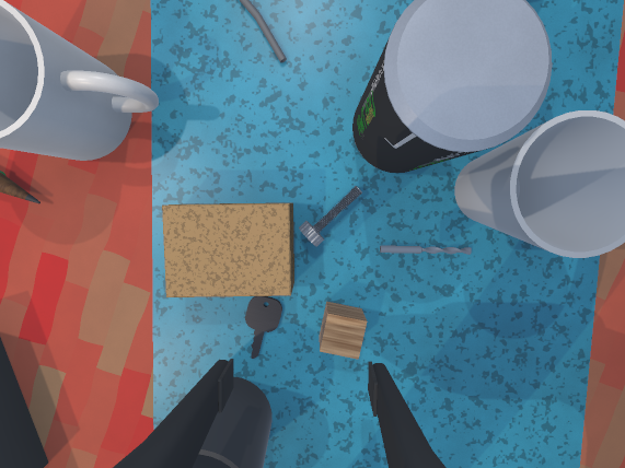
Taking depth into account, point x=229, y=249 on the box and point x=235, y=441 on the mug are 4.5 inches apart.
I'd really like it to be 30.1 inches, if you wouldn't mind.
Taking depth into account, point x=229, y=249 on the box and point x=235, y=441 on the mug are 4.5 inches apart.
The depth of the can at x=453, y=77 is 5 inches.
